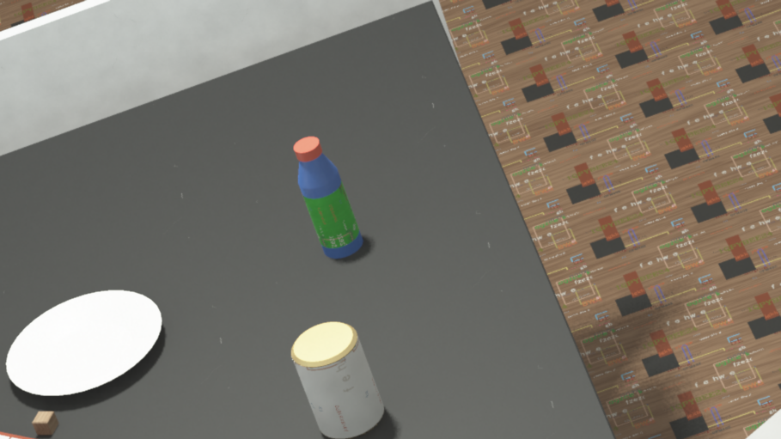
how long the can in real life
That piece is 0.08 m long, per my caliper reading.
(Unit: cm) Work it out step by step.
True span ≈ 8.0 cm (from the question)
So the length is 8.0 cm.
